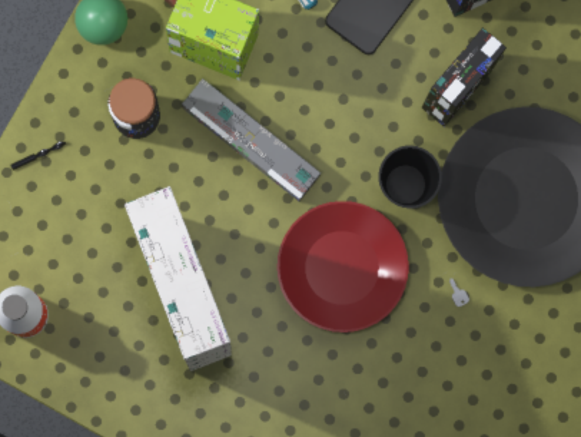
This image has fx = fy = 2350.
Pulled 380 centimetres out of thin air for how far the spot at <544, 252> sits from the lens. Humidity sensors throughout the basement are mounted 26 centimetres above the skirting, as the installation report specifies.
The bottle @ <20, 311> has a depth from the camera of 280 centimetres.
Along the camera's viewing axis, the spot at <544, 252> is 297 centimetres out.
